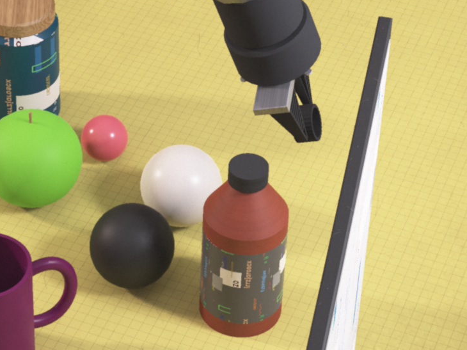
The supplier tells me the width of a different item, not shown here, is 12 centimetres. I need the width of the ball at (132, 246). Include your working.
Distance from the camera ~ 139.0 cm
Edges: (89, 246), (174, 246)
Size in the image = 174 - 89 = 85 px
Focal length ~ 1800 px
Physical size = distance from the camera * size in the image / focal length = 139.0 * 85 / 1800 = 6.6 cm
